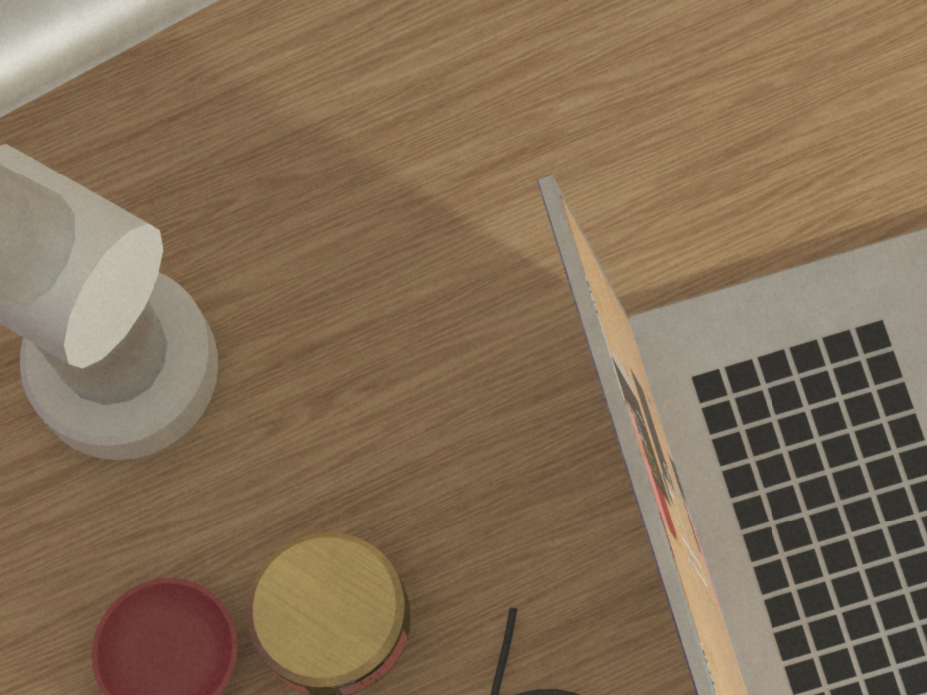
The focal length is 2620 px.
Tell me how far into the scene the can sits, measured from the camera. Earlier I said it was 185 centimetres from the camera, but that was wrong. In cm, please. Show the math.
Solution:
True span ≈ 8.4 cm
Endpoints: (260, 656), (396, 574)
Span in the image = √((396 − 260)² + (656 − 574)²) = 159 px
Distance from the camera = focal length × true span / span in the image = 2620 × 8.4 / 159 = 138.4 cm
